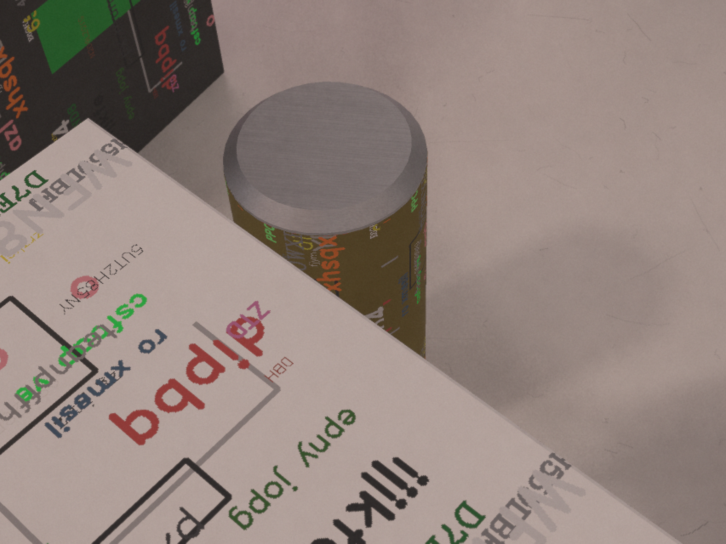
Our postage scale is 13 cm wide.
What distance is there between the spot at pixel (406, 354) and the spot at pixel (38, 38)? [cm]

28.5 cm

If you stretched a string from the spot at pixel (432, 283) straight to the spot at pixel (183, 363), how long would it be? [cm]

28 cm

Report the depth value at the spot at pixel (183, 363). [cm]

15.1 cm

